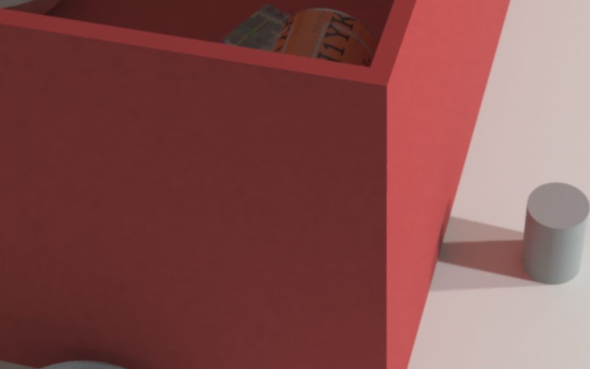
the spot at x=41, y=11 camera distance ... 83 centimeters
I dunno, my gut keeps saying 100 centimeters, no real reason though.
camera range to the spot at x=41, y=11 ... 83 centimeters
